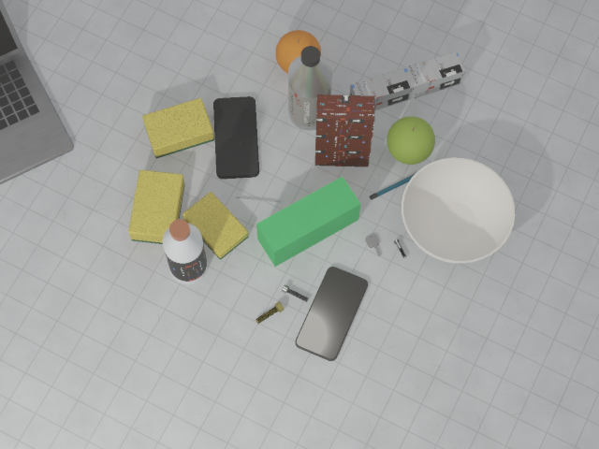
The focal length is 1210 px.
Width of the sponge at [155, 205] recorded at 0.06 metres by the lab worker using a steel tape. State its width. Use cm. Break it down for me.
Physical span ≈ 6.0 cm, as given
So the width is 6.0 cm.
